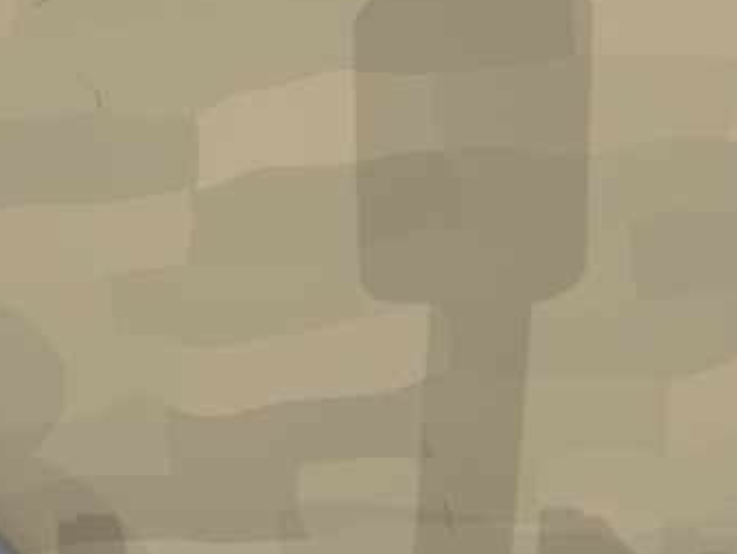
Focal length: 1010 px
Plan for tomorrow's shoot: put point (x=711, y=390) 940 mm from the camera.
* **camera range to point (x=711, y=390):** 178 mm
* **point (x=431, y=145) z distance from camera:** 165 mm
